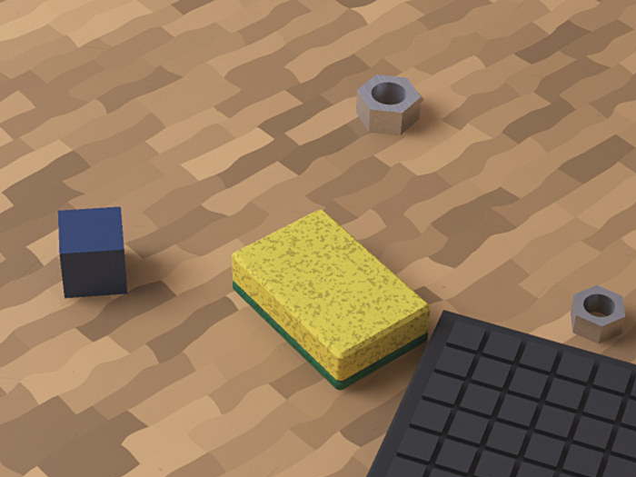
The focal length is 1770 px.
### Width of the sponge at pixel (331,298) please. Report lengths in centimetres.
6.3 centimetres

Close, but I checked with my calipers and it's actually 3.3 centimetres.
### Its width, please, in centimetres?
3.3 centimetres

